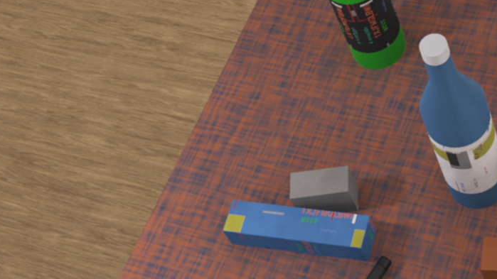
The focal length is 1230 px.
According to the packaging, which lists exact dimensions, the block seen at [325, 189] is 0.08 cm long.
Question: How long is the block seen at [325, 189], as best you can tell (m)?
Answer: About 0.08m, going by the photo. Is 0.08 cm a typo?

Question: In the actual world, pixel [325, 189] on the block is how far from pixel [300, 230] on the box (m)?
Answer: 0.06m

